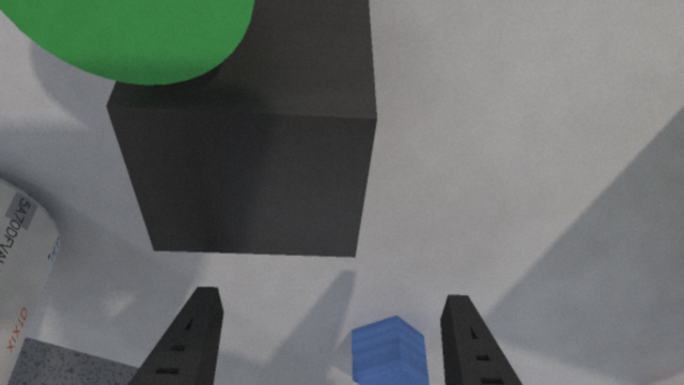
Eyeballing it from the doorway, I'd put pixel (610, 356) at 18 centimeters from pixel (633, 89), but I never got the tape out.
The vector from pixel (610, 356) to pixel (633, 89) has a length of 15.1 centimeters.
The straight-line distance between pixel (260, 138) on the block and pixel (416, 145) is 6 centimeters.
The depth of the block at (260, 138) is 8.8 centimeters.
